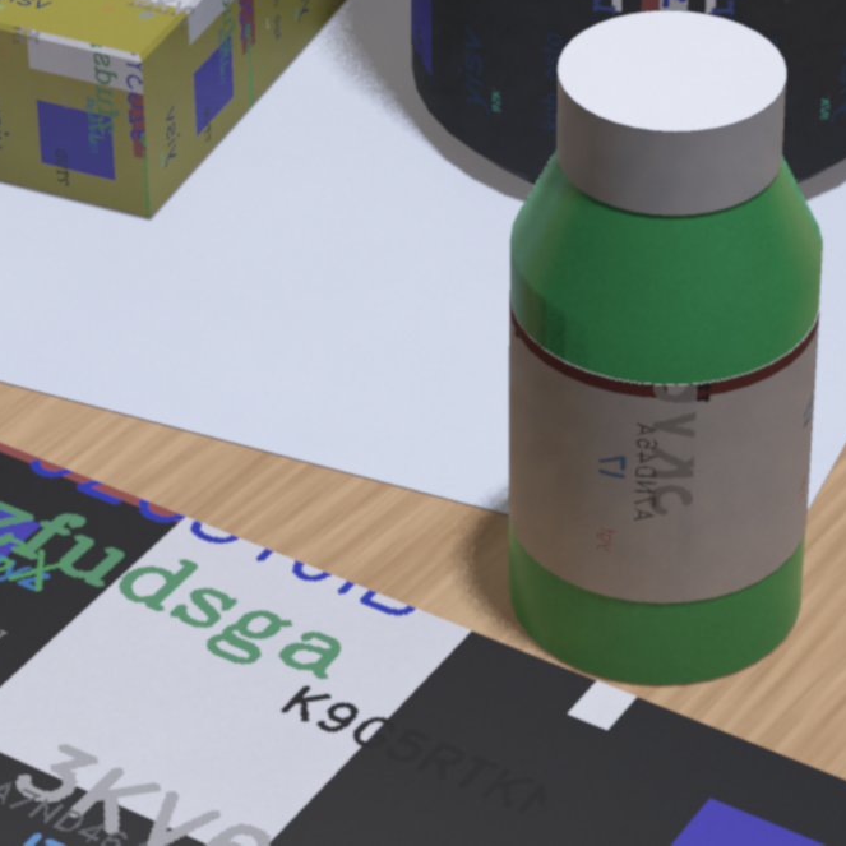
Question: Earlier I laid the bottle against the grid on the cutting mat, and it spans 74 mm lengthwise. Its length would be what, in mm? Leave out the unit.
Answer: 74

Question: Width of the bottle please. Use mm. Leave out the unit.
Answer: 32

